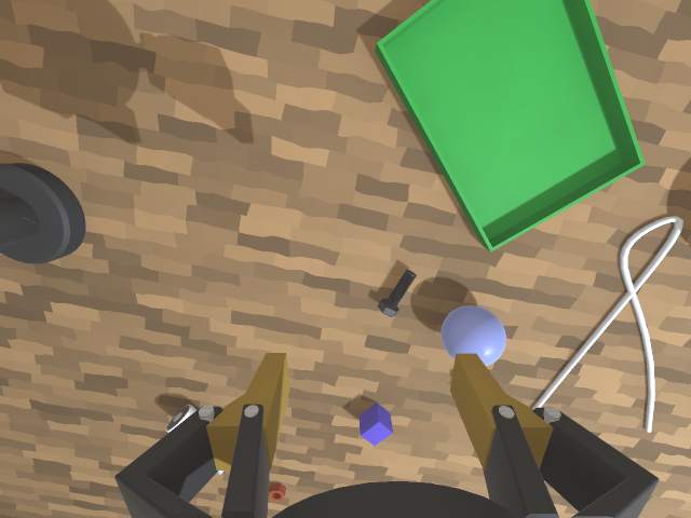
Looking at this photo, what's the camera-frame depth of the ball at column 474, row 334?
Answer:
approximately 26.1 centimetres
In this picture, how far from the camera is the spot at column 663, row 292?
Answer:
approximately 29.9 centimetres
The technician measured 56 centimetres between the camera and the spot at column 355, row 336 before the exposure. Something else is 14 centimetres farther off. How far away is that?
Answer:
70 centimetres
